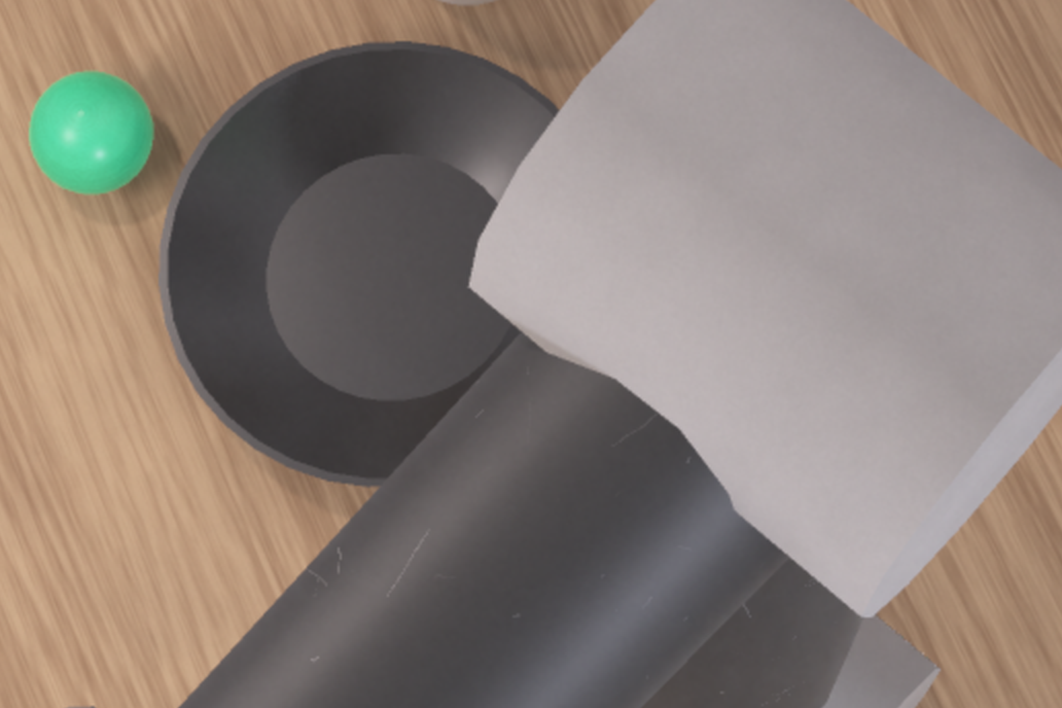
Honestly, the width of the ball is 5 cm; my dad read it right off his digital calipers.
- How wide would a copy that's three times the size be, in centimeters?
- 15 cm.
